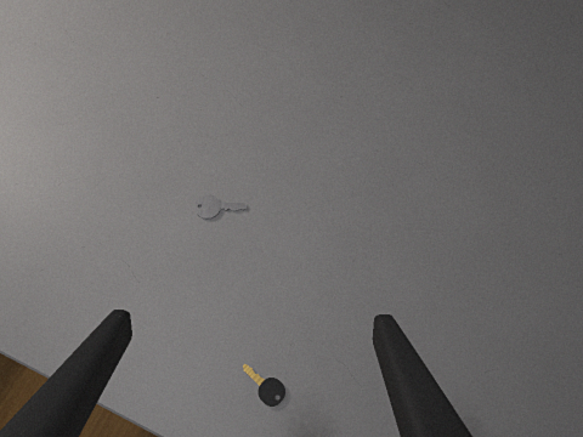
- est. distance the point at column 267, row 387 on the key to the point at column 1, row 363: 89 centimetres
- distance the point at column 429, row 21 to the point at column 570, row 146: 20 centimetres
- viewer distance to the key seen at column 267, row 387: 40 centimetres
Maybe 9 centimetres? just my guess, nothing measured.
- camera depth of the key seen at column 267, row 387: 40 centimetres
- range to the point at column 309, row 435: 39 centimetres
